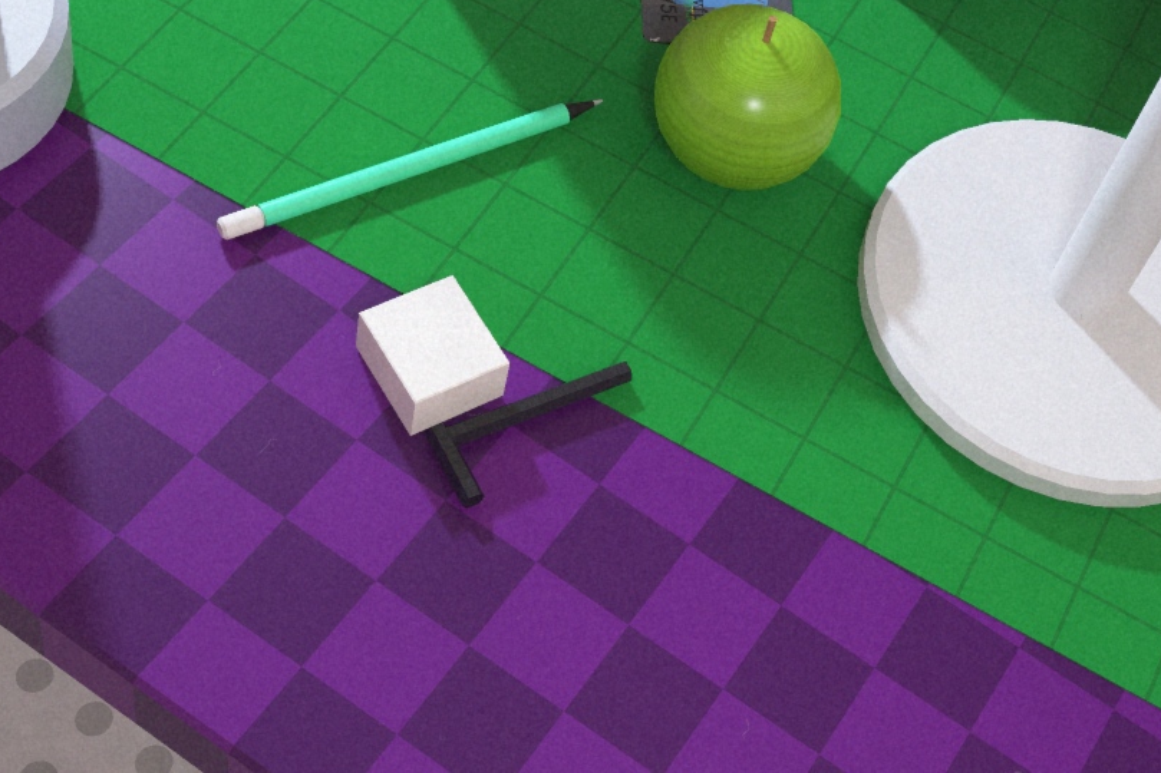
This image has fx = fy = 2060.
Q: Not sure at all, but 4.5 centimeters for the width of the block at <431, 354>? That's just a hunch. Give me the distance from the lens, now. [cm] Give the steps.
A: True span ≈ 3.4 cm
Opposite edges: (379, 385), (482, 322)
Apparent span = √((482 − 379)² + (385 − 322)²) = 121 px
Depth = focal length × true span / apparent span = 2060 × 3.4 / 121 = 57.9 cm
